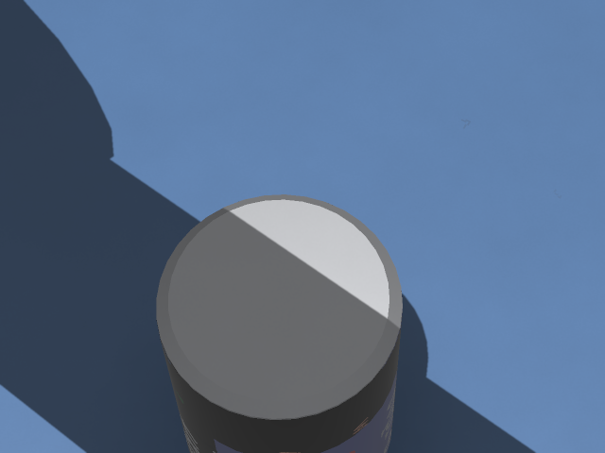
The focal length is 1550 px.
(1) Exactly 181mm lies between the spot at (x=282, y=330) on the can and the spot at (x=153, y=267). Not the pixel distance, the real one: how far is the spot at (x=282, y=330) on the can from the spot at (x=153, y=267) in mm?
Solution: 181
